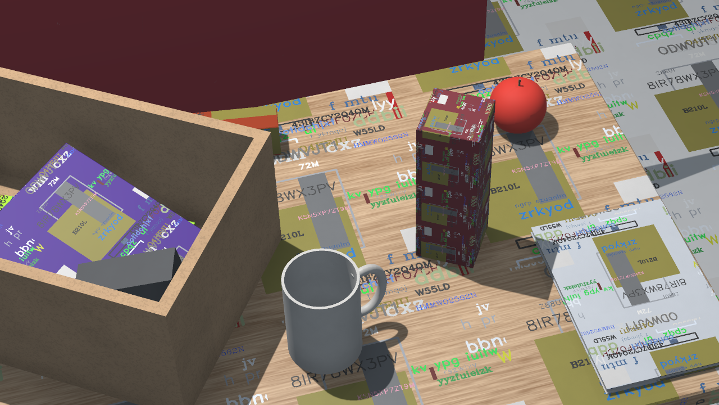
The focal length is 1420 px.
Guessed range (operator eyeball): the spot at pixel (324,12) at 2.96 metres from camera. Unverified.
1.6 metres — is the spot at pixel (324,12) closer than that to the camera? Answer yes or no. No.
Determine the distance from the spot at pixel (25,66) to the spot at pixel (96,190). 0.59 metres.
